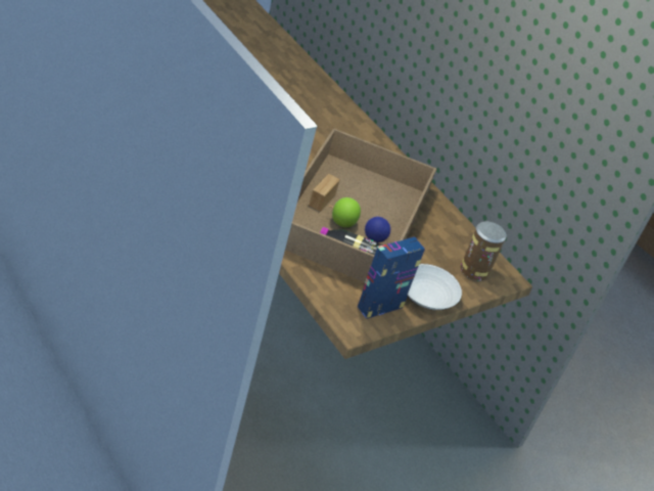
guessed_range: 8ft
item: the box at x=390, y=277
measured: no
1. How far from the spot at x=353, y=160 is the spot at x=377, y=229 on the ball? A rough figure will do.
1ft.
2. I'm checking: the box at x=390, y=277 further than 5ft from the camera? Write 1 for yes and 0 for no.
1
